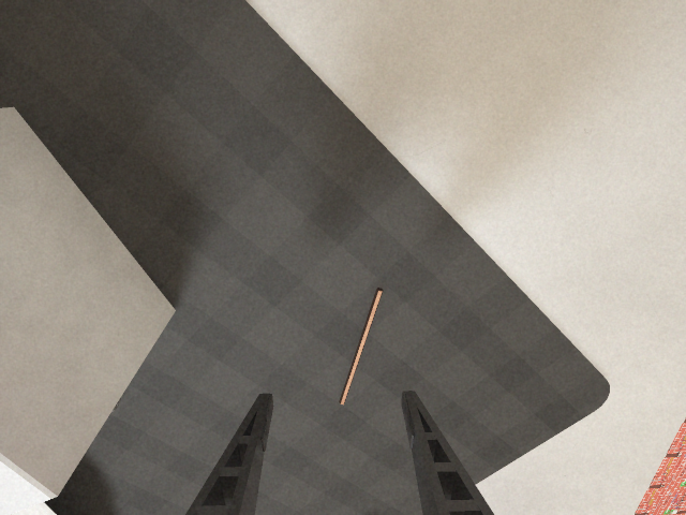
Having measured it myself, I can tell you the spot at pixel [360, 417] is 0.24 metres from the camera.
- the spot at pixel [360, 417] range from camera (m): 0.24
